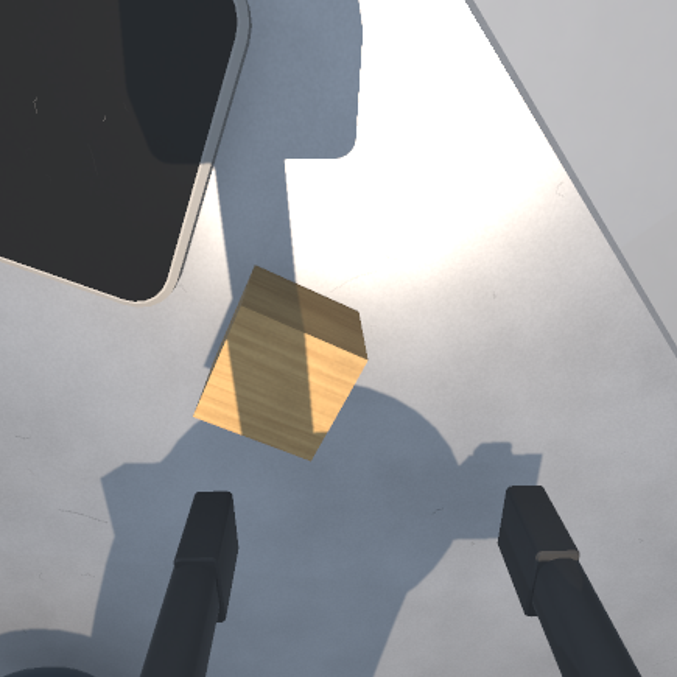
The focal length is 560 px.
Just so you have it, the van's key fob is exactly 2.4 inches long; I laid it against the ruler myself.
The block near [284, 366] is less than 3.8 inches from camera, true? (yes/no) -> no
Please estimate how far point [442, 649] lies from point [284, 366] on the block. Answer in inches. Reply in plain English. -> Somewhere around 5.5 inches.
